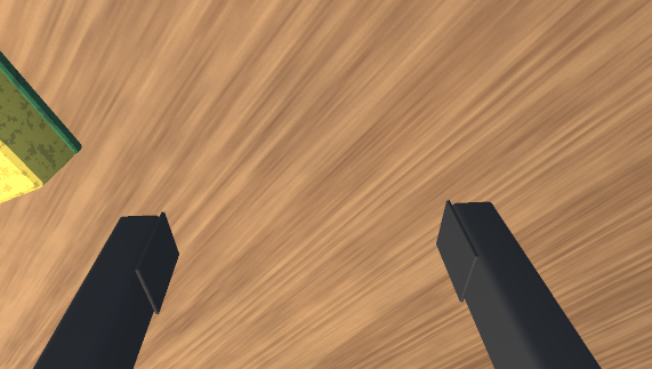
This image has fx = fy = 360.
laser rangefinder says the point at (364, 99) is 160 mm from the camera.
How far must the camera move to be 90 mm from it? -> 70 mm
